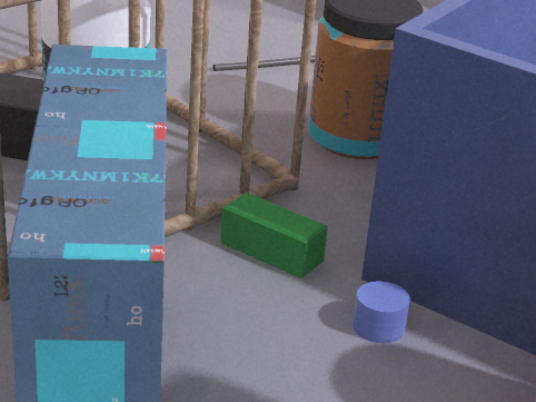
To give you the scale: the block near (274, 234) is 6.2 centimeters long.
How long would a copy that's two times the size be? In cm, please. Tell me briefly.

It works out to 12.4 centimeters.

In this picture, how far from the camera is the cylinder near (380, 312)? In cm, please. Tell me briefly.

That's 61.6 centimeters.

